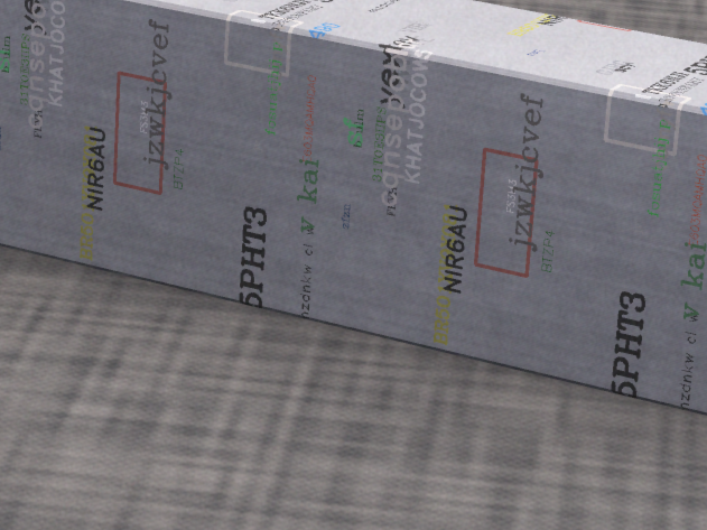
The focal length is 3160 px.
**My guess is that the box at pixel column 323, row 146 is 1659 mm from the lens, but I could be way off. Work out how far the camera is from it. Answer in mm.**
499 mm.

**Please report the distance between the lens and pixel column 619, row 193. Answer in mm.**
477 mm.

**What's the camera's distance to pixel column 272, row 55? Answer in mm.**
499 mm.

